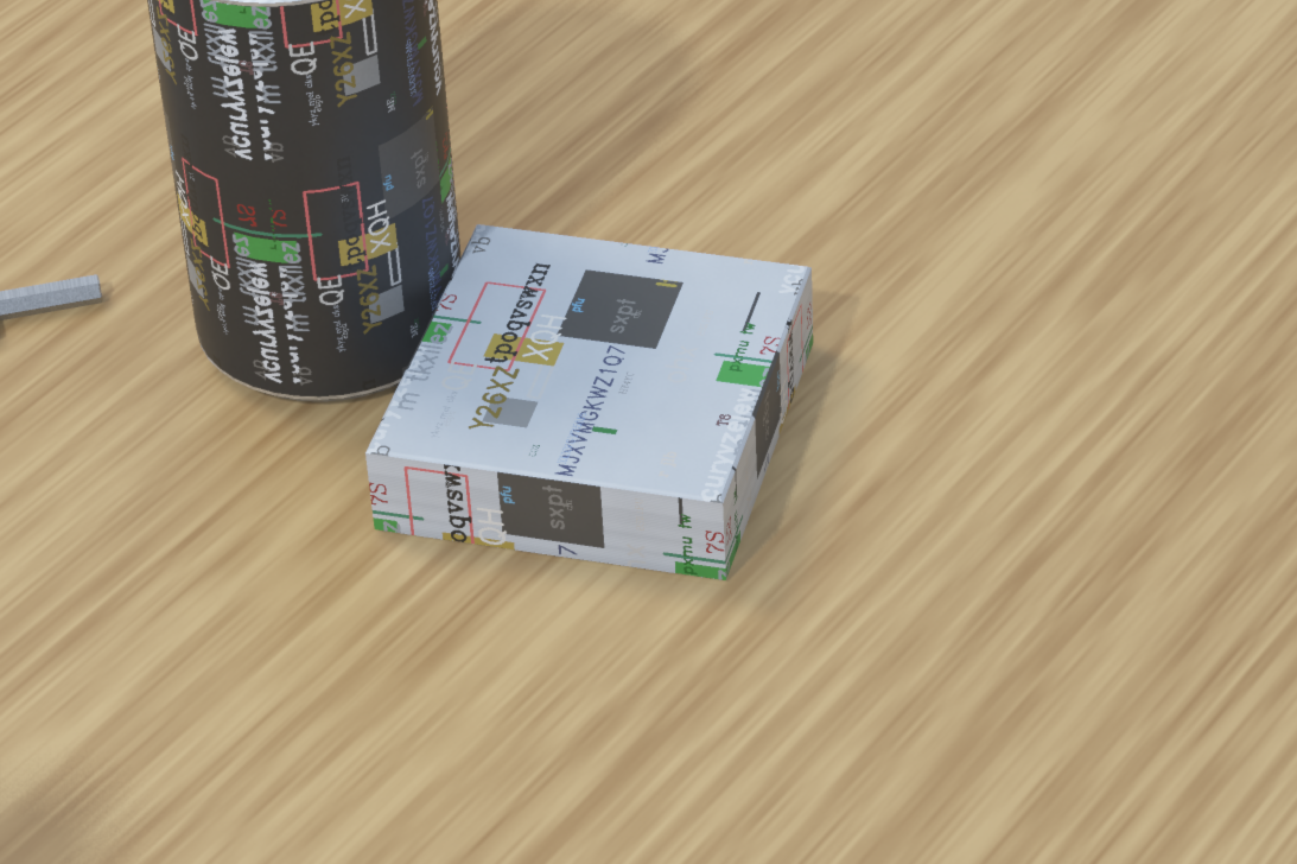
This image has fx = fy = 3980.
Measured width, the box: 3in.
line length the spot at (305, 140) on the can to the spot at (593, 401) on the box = 3in
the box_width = 3in
